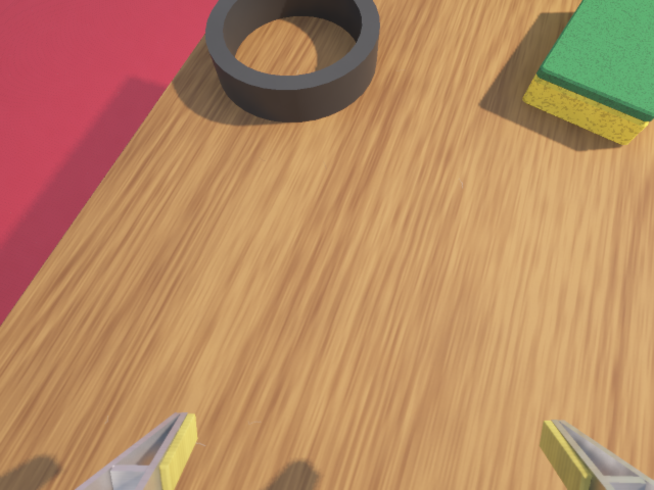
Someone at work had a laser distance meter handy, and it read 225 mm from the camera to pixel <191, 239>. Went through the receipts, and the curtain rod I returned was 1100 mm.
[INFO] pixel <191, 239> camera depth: 225 mm
